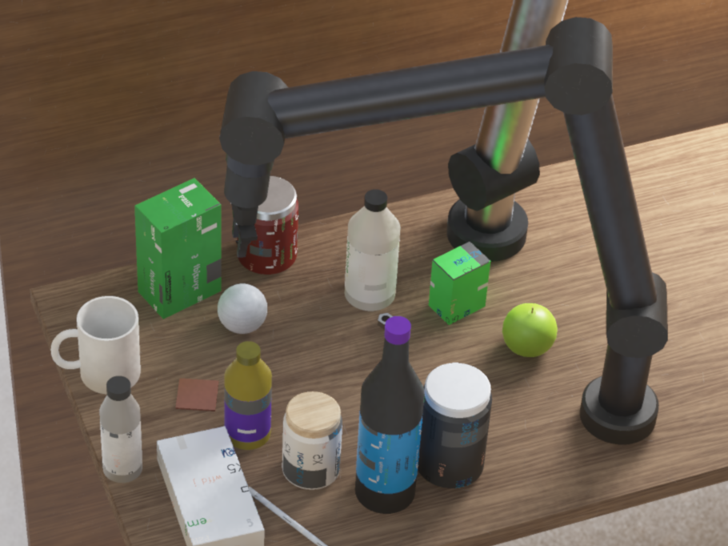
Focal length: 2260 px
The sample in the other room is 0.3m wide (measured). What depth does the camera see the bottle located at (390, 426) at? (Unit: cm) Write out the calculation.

Actual span ≈ 7.5 cm
Endpoints: (360, 412), (422, 417)
Span in pixels = √((422 - 360)² + (417 - 412)²) = 62 px
Distance = focal length · actual span / span in pixels = 2260 · 7.5 / 62 = 273.4 cm
